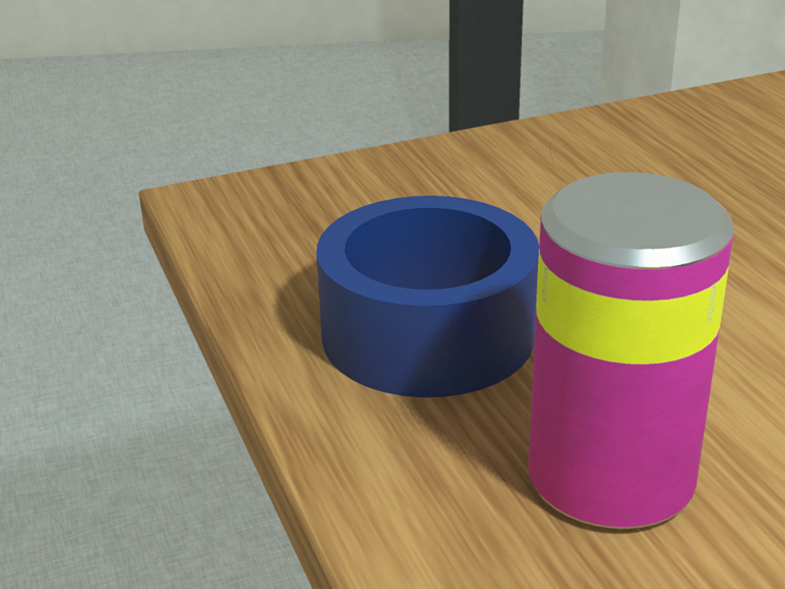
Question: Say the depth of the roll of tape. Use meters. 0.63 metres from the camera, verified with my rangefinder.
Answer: 0.63 metres

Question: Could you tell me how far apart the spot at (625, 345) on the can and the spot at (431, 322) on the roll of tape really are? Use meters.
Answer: 0.148 metres

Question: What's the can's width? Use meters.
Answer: 0.08 metres

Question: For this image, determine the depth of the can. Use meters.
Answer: 0.504 metres

